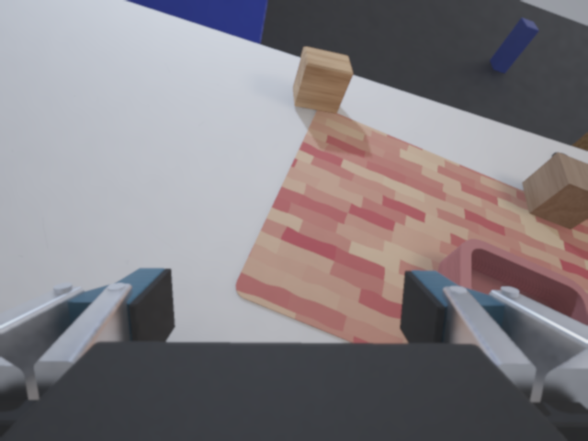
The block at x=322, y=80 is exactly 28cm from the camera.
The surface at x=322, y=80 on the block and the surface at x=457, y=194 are 14.8cm apart.
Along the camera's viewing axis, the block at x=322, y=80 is 28cm out.
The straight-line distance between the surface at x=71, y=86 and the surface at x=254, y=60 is 15.8cm.
